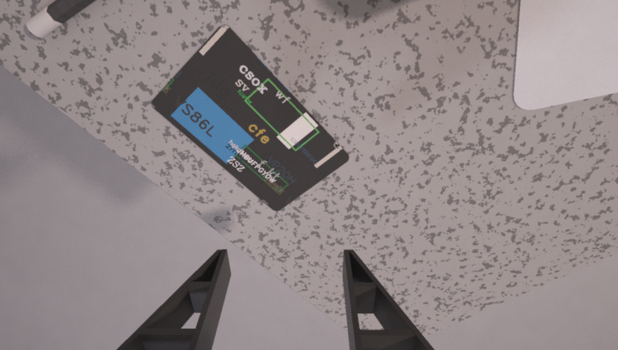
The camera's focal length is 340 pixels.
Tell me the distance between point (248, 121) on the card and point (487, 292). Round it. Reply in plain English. Close to 8 inches.
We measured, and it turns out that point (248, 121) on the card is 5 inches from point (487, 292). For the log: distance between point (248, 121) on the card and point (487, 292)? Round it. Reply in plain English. Straight line: 5 inches.
